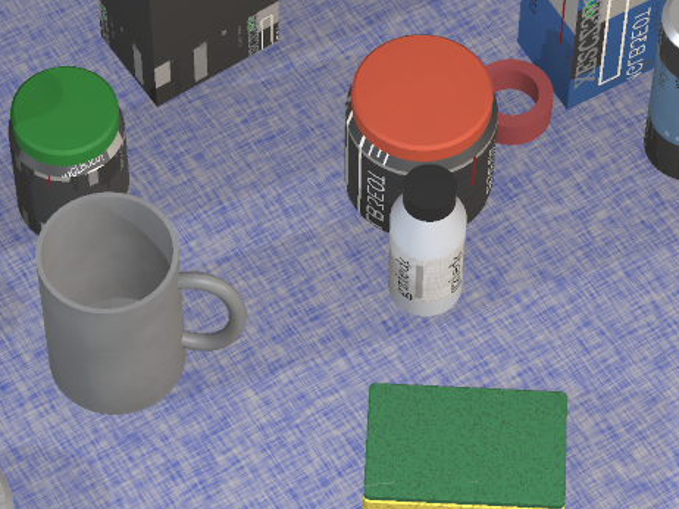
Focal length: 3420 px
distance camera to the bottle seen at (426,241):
1.9 m
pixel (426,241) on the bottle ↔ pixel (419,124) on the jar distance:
0.07 m
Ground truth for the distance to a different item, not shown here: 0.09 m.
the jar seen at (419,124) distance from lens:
1.92 m
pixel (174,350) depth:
1.91 m
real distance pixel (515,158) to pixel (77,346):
0.31 m
